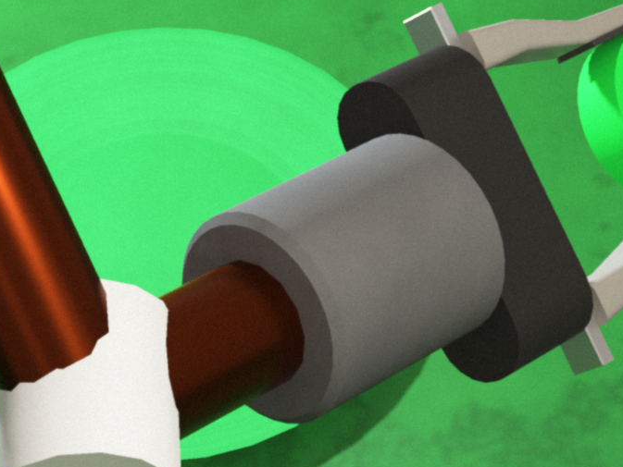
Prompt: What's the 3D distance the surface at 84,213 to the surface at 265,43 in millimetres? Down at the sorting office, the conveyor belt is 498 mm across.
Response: approx. 123 mm

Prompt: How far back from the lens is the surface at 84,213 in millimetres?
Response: approx. 1357 mm

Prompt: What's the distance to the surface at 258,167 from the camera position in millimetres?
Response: approx. 1372 mm

